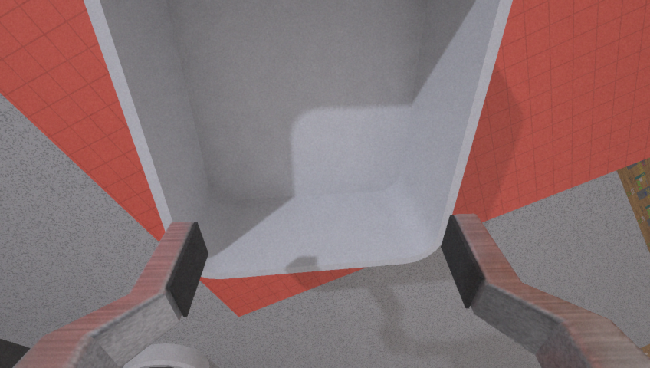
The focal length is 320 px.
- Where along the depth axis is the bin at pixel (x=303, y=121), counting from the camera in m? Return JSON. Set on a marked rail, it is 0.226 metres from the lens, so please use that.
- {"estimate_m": 0.226}
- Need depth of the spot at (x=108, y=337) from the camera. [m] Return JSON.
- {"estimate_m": 0.089}
